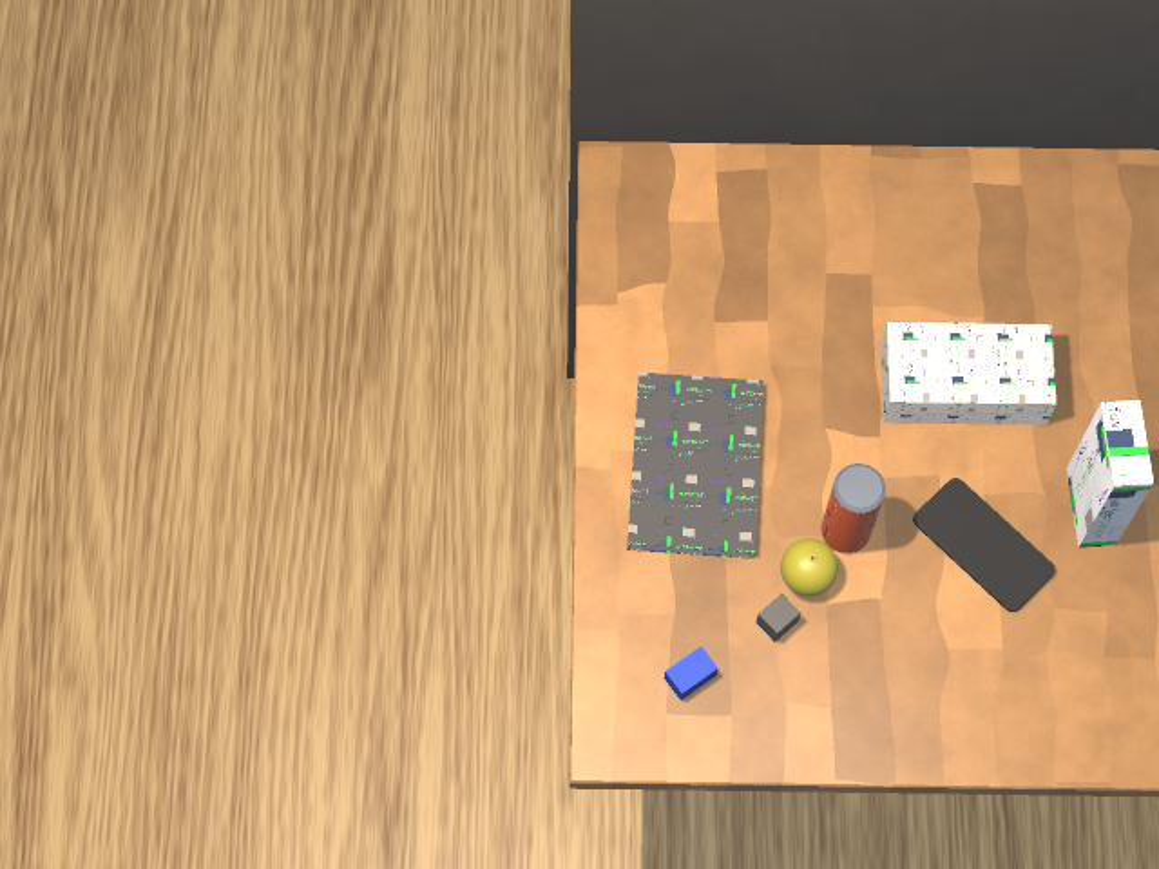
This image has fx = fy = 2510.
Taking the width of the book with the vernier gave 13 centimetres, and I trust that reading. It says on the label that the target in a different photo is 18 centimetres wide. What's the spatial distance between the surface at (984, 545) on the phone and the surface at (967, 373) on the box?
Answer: 18 centimetres
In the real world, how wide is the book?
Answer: 13 centimetres
